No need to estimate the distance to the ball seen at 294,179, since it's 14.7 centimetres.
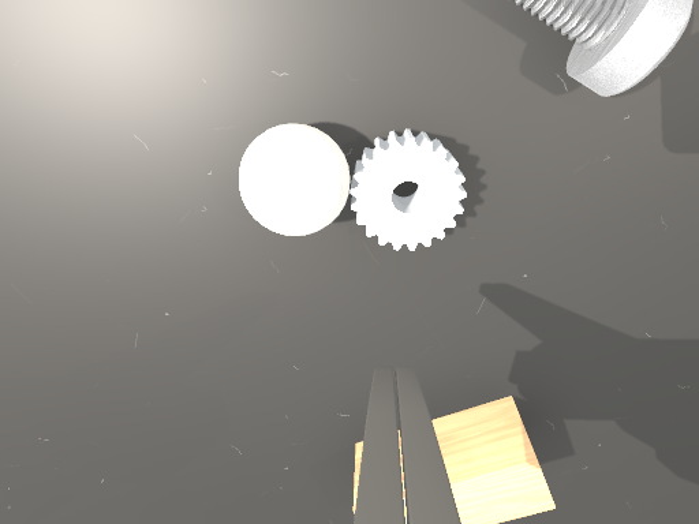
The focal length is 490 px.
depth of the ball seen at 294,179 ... 14.7 centimetres.
